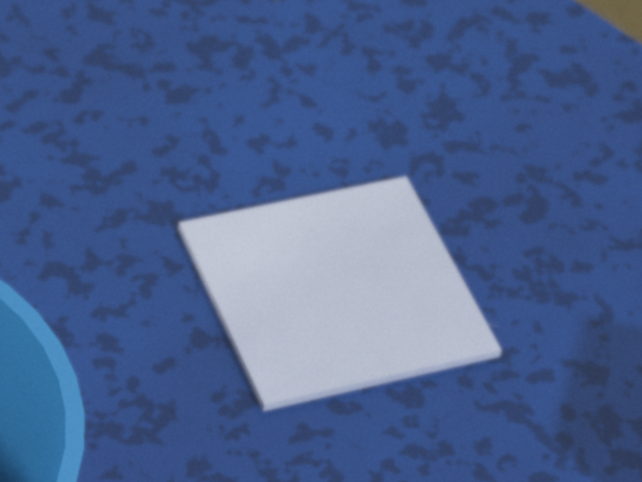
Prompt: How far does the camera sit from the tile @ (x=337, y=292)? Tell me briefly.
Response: About 0.596m.

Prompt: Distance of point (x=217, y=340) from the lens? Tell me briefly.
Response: Estimated at 0.585m.

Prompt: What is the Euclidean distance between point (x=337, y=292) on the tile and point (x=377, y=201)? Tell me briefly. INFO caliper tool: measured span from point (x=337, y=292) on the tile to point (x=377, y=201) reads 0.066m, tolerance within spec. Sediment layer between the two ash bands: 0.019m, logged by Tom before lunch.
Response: I get 0.066m.

